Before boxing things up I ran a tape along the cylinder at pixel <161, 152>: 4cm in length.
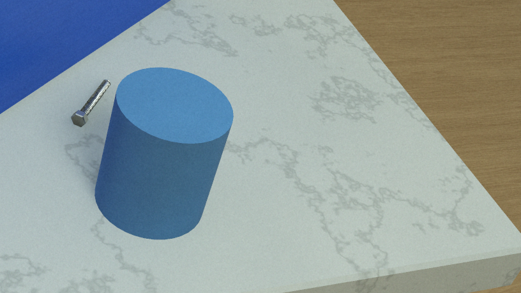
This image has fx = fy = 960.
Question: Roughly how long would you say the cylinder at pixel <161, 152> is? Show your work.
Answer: Actual size = 4.0 cm (from the question)
So the length is 4.0 cm.
